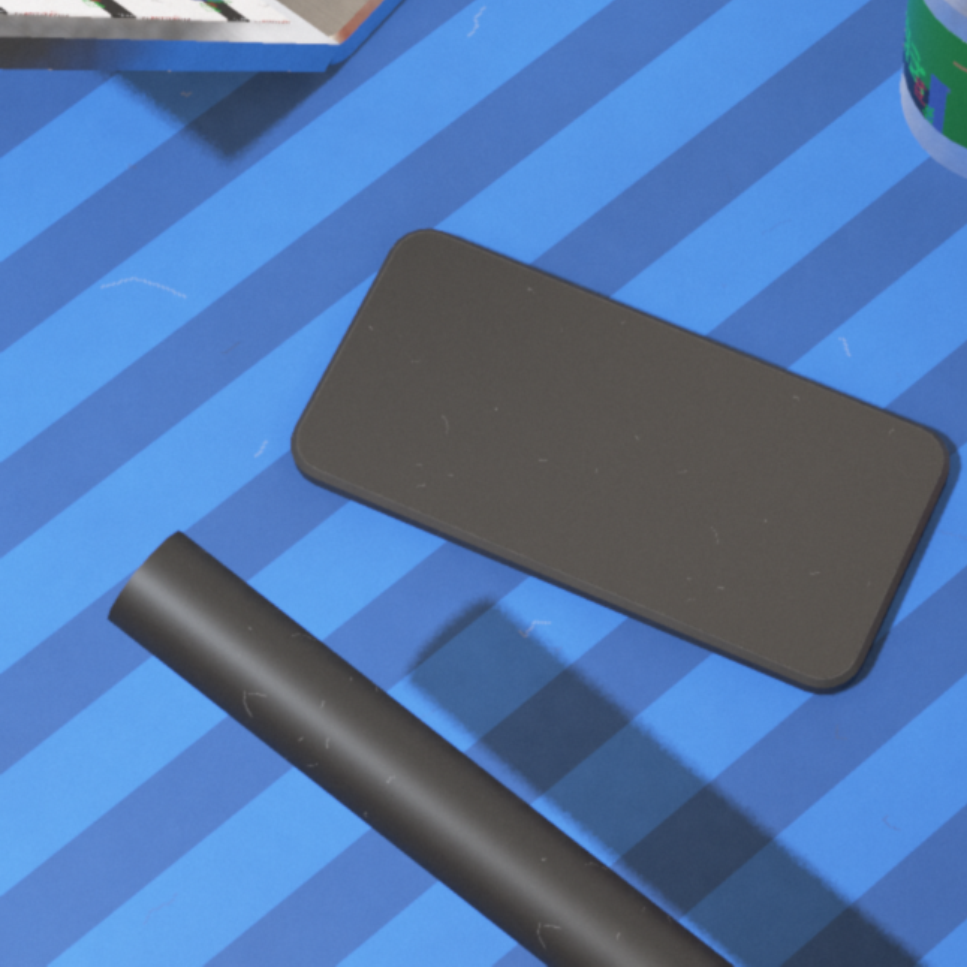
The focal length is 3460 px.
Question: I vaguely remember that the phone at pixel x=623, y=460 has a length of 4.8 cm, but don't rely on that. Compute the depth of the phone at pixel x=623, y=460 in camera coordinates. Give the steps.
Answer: Actual span ≈ 14.4 cm
Opposite edges: (341, 338), (902, 575)
Apparent span = √((902 - 341)² + (575 - 338)²) = 609 px
Distance from the camera = focal length × actual span / apparent span = 3460 × 14.4 / 609 = 81.8 cm
